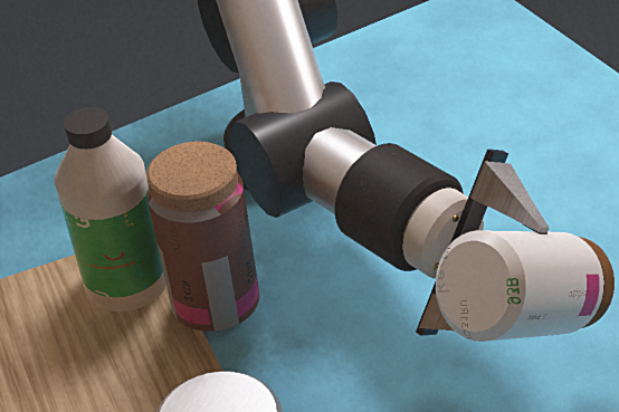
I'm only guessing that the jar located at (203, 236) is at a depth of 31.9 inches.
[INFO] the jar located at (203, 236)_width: 2.5 inches.
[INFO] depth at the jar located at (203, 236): 34.5 inches.
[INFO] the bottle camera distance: 35.5 inches.
